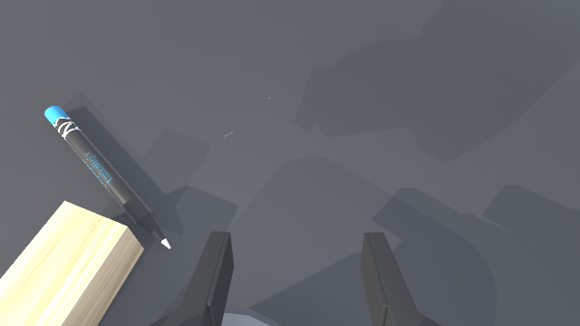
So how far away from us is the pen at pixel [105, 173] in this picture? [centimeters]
19.2
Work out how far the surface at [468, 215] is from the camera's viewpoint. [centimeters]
21.9
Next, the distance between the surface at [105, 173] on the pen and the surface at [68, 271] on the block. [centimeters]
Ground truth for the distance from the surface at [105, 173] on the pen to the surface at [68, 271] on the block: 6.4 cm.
6.4
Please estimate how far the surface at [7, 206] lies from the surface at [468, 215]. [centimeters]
26.6
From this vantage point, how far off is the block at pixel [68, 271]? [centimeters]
14.3
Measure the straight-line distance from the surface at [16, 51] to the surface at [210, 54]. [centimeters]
13.3
